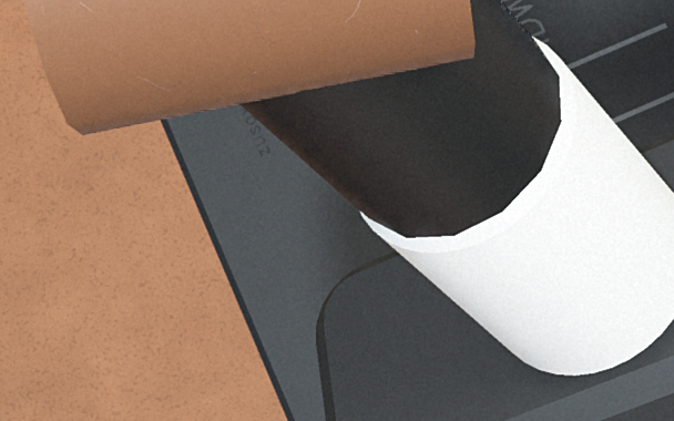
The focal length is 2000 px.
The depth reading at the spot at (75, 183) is 1441 millimetres.
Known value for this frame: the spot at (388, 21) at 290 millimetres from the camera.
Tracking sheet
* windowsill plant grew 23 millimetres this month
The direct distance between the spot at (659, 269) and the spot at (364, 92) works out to 93 millimetres.
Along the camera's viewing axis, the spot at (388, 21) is 290 millimetres out.
